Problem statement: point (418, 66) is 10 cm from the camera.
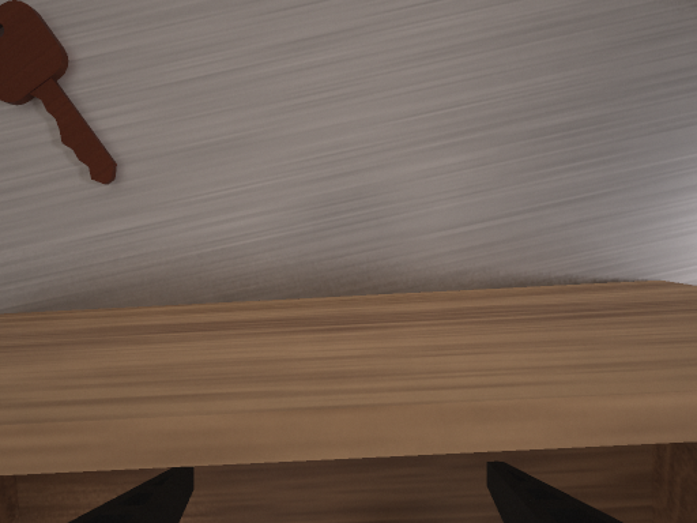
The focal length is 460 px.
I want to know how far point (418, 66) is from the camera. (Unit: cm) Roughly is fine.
10 cm.
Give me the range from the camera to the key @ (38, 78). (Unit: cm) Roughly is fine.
10 cm.
